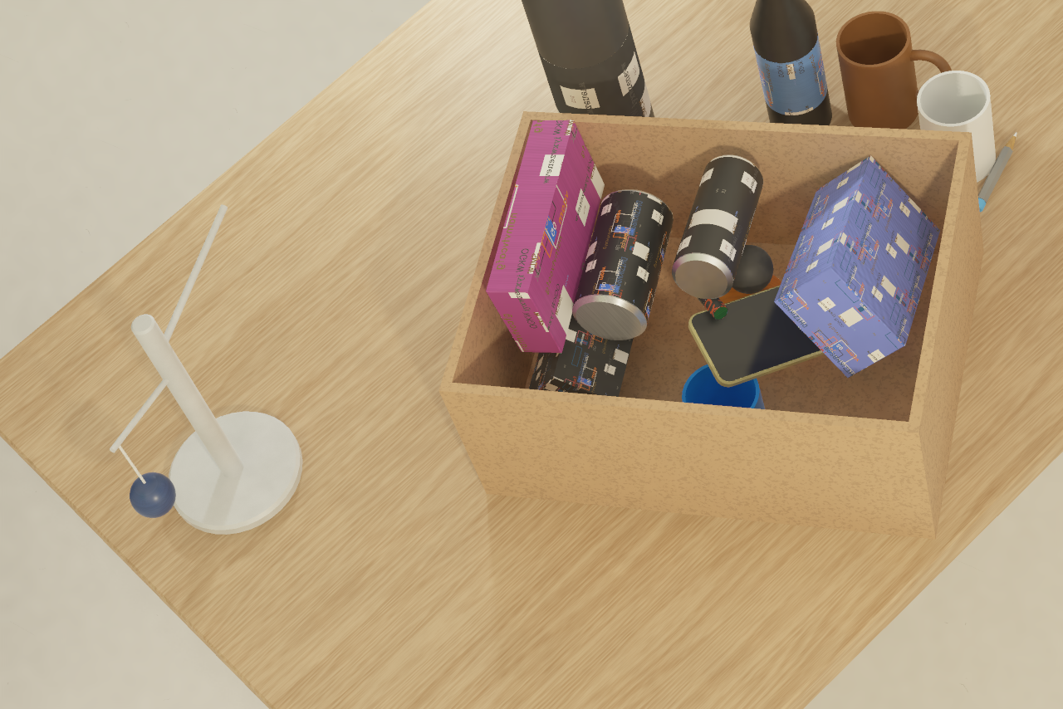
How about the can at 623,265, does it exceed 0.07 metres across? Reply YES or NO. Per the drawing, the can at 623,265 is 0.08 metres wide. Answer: YES
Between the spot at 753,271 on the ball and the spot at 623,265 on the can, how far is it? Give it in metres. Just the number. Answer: 0.14
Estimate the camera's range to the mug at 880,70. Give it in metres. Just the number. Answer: 2.62
